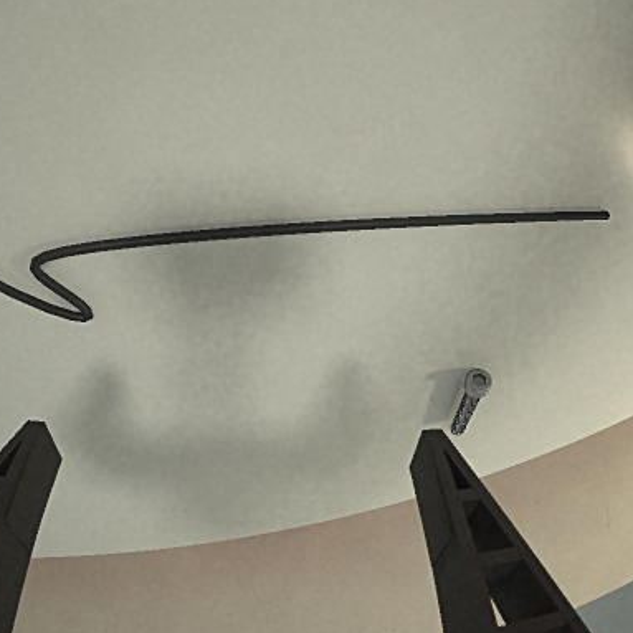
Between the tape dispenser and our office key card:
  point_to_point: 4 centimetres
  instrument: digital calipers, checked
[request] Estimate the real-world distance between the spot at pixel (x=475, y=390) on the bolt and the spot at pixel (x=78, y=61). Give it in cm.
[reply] 23.2
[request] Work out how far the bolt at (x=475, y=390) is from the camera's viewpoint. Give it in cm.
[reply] 24.5
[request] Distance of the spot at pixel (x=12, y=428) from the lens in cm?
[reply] 21.9
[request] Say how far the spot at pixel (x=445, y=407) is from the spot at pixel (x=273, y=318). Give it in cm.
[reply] 15
